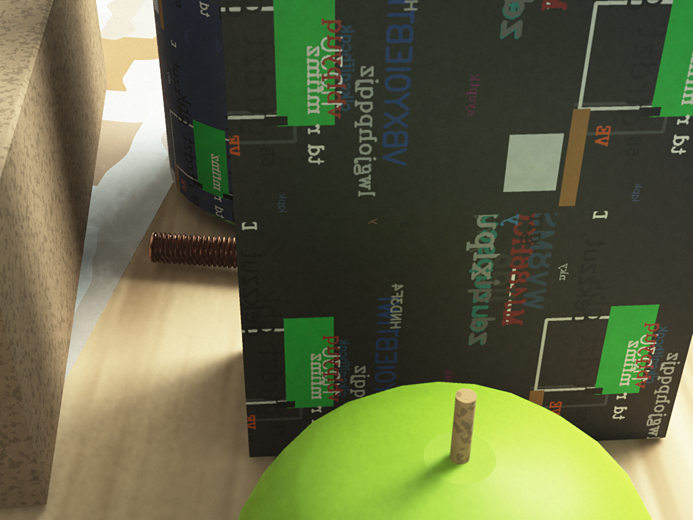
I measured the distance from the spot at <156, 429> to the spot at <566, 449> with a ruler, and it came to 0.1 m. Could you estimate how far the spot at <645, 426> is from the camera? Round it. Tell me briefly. 0.19 m from the camera.
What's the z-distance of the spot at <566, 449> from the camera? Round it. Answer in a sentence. It's 0.12 m away.
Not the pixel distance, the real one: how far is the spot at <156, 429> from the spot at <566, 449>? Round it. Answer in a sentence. I get 0.1 m.
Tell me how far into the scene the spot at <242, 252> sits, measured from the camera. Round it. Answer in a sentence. That's 0.16 m.
